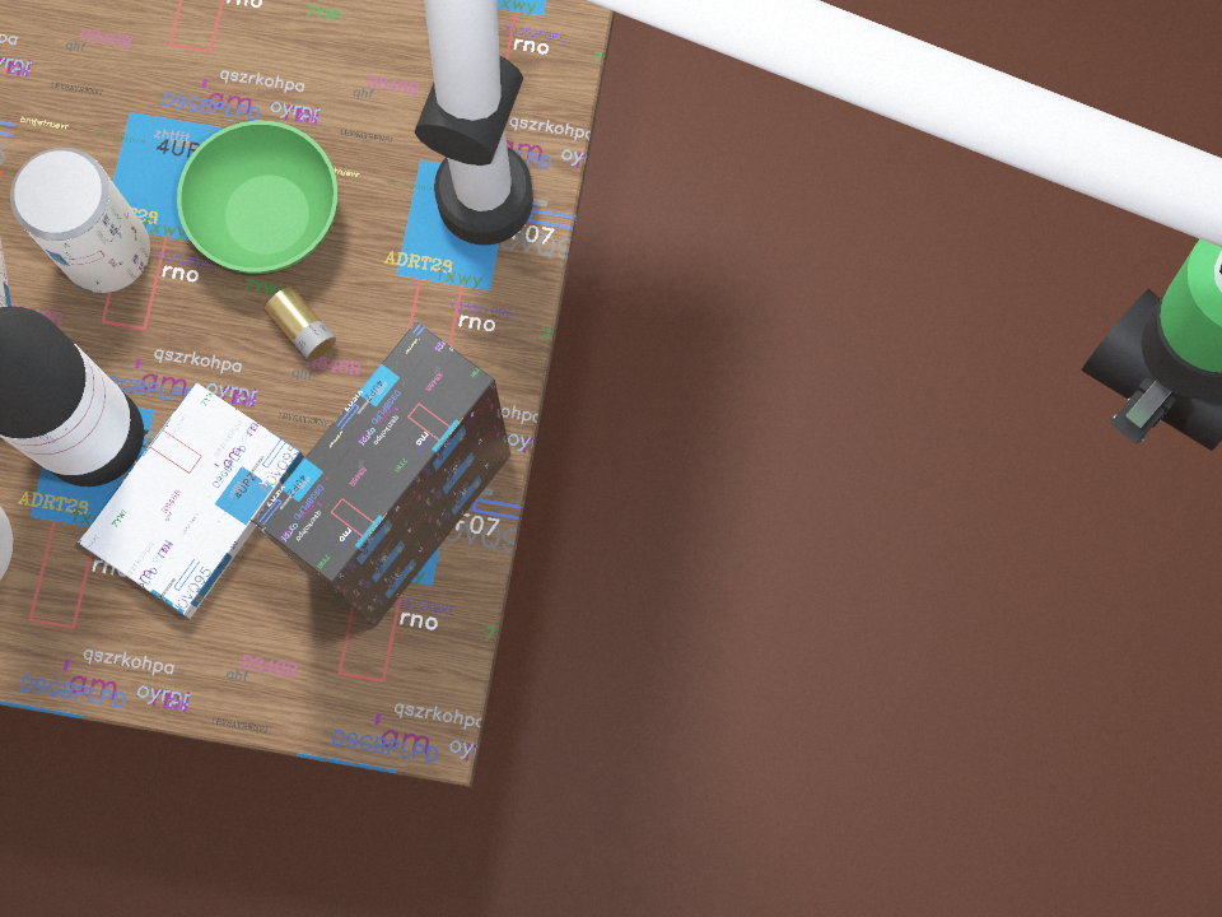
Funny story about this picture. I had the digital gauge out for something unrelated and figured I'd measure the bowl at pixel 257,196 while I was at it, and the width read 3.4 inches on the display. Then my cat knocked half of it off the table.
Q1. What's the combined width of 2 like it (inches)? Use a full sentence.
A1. Going by the figure you gave, it's 6.8 inches.

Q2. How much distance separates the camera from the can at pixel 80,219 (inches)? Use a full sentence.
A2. Measured from the camera, the can at pixel 80,219 is 35.9 inches away.

